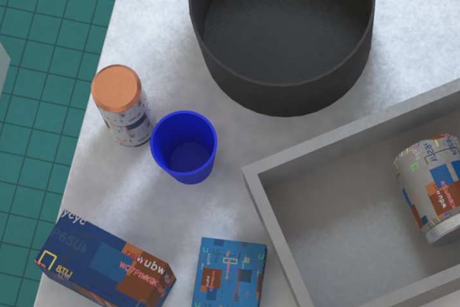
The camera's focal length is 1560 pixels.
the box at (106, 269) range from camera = 1.64 metres
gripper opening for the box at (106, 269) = 0.07 metres
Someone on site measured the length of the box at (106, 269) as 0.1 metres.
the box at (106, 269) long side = 0.1 metres
